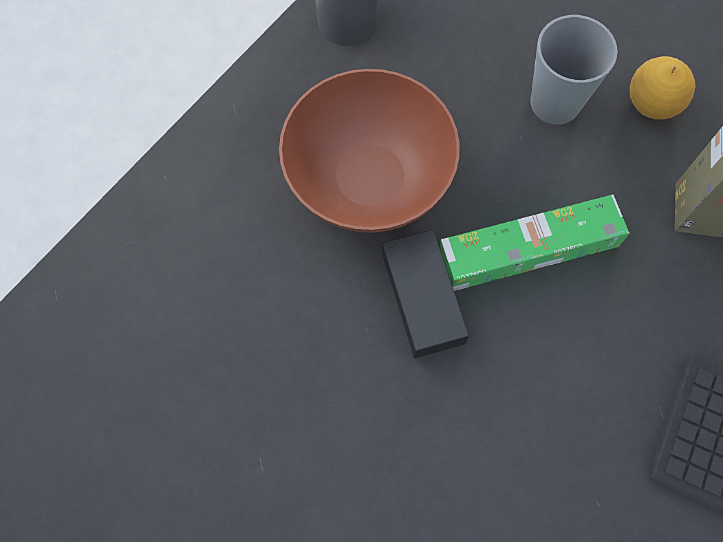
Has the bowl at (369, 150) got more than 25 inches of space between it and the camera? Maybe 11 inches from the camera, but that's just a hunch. yes
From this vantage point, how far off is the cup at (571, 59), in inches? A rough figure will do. About 34 inches.
